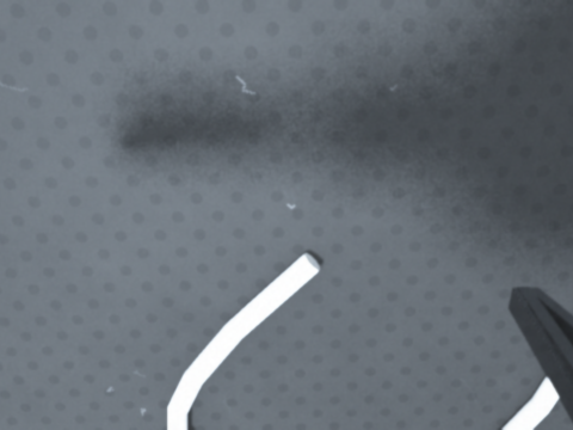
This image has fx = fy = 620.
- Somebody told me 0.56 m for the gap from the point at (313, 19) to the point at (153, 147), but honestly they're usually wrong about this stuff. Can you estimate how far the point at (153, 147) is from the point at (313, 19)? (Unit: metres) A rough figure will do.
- Approx. 0.06 m.
